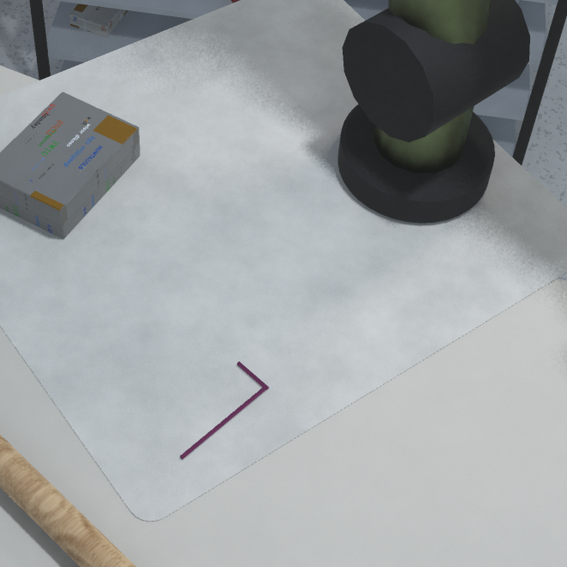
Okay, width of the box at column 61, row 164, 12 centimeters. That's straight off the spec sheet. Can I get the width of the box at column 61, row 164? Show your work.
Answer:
True size ~ 12.0 cm (as stated)
Answer: 12.0 cm
